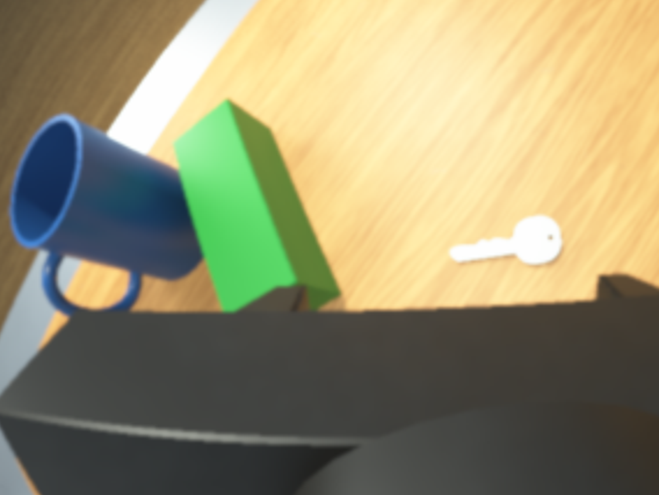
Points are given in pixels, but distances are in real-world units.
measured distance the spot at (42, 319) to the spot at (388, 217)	34.2 cm
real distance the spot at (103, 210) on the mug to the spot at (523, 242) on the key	22.1 cm
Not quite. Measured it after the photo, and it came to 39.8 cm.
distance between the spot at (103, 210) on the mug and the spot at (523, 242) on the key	39.8 cm
